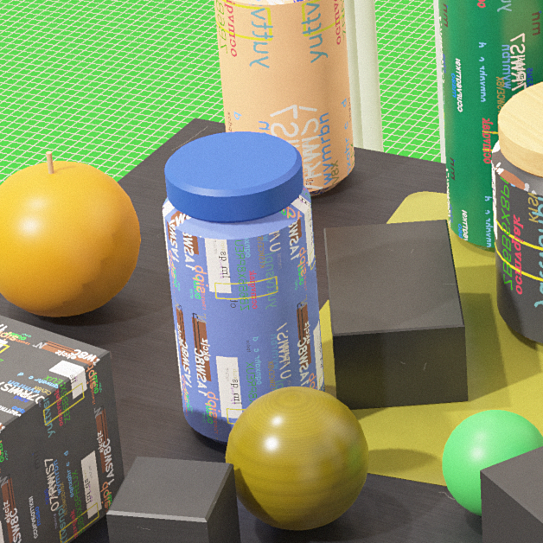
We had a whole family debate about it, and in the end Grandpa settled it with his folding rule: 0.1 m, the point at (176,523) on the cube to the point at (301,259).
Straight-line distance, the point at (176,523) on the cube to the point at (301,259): 0.1 m.
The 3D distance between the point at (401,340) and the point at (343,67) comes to 0.16 m.
